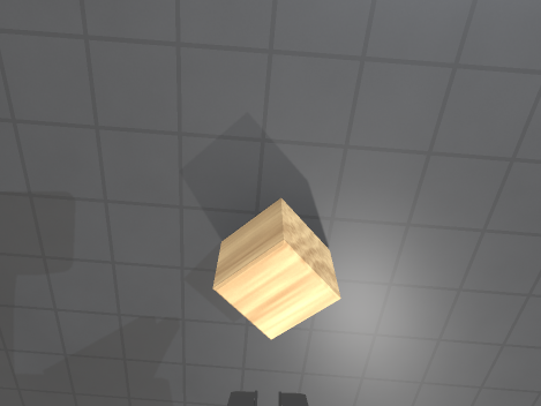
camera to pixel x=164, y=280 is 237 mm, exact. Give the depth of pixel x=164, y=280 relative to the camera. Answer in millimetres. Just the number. 237
